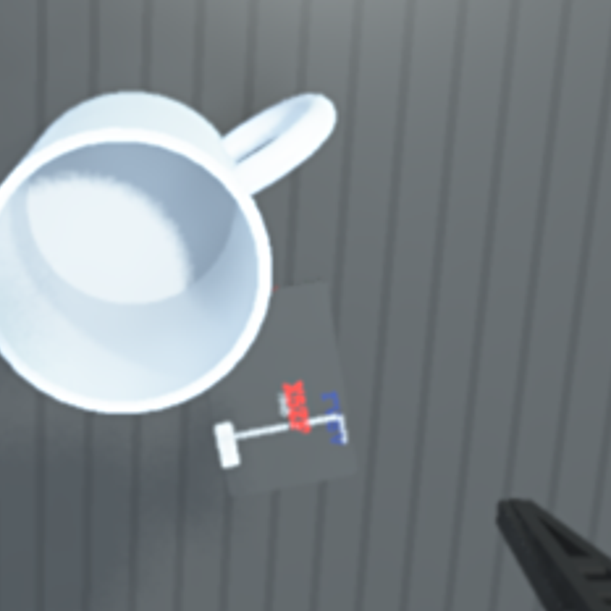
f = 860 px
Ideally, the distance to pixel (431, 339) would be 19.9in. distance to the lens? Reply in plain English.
The camera is 14.3in from pixel (431, 339).
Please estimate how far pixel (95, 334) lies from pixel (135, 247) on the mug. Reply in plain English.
Straight line: 1.7in.
